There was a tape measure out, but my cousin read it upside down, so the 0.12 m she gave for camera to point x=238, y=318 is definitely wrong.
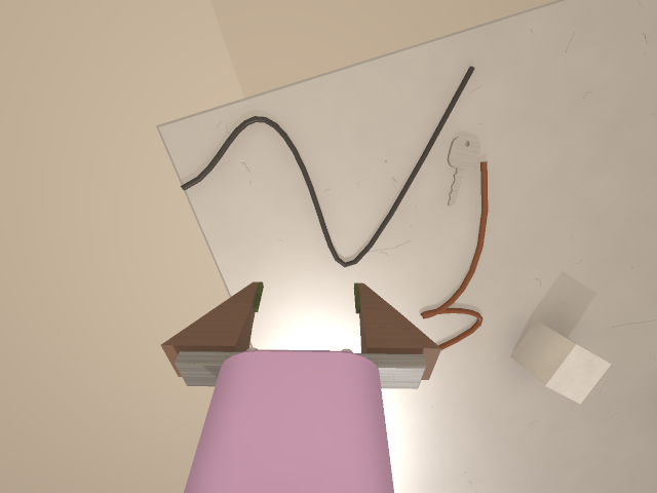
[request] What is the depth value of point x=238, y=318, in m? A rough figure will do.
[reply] 0.14 m
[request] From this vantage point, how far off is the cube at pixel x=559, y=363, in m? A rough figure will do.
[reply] 0.26 m
